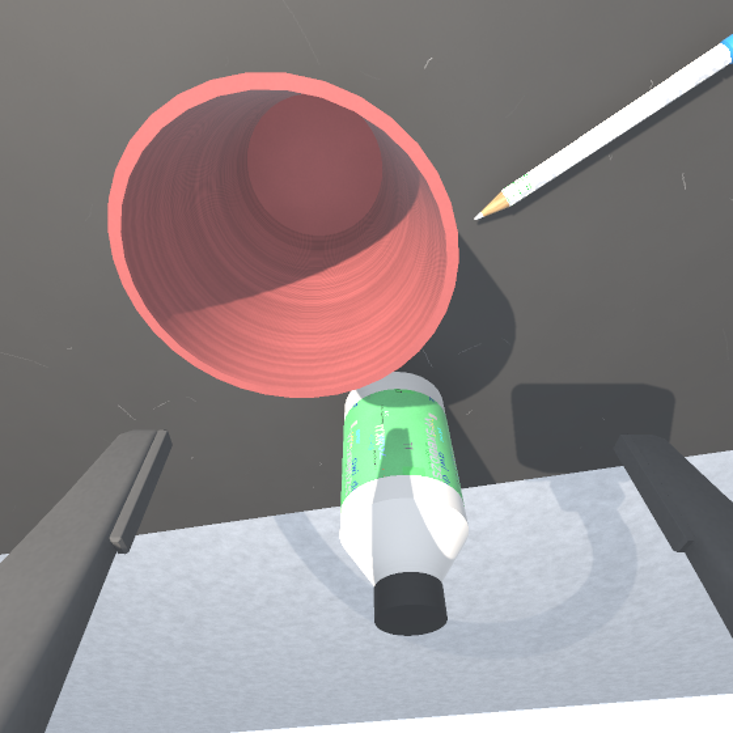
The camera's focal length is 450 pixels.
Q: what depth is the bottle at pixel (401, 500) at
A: 19.7 cm
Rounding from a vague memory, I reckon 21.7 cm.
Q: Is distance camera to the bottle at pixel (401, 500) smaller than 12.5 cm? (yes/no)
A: no
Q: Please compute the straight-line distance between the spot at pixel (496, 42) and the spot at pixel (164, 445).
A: 17.9 cm
